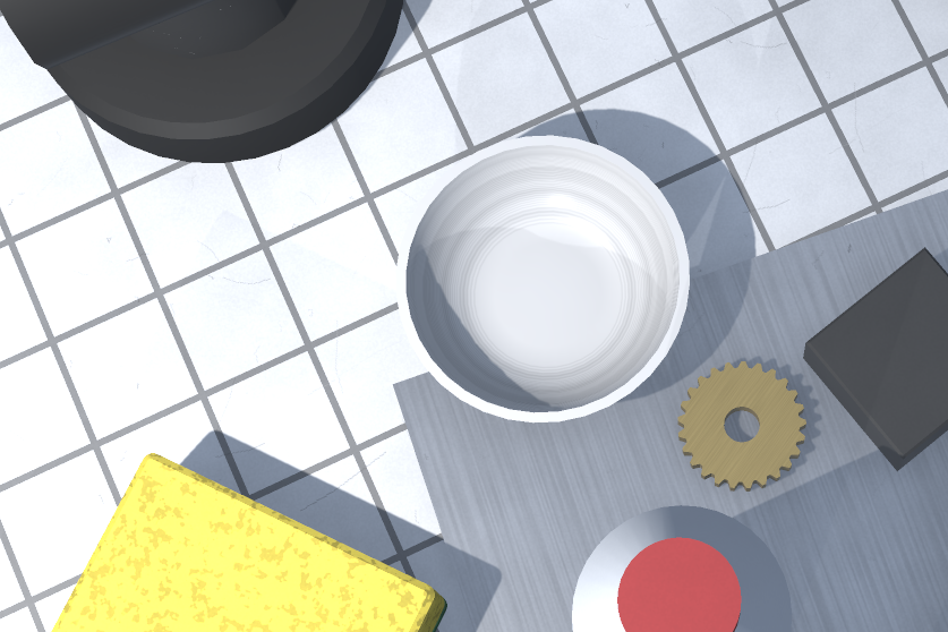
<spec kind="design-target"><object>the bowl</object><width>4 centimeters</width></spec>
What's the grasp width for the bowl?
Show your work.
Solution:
Depth ≈ 74.6 cm
Edges: (396, 279), (689, 279)
Apparent size = 689 - 396 = 293 px
Focal length ≈ 2530 px
Actual size = depth · apparent size / focal length = 74.6 · 293 / 2530 = 8.6 cm
